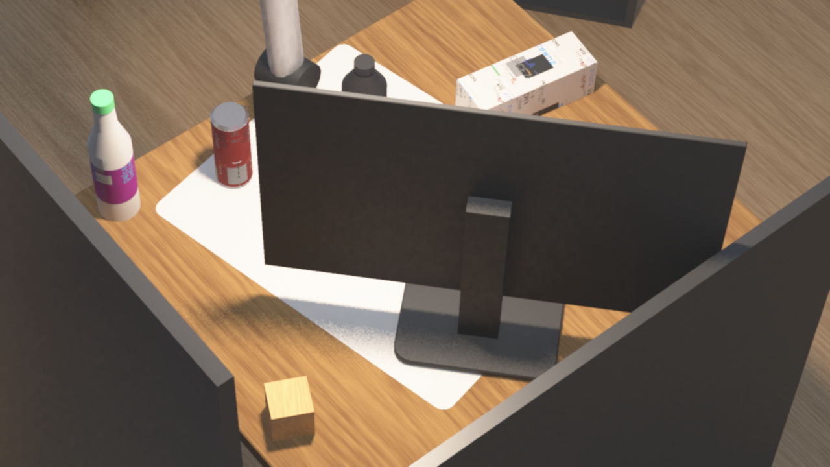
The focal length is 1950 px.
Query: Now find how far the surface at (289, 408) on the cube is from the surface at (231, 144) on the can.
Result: 0.41 meters.
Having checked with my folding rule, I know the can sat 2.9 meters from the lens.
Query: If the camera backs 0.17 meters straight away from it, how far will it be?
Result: 3.07 meters.
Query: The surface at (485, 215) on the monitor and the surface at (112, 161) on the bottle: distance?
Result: 0.59 meters.
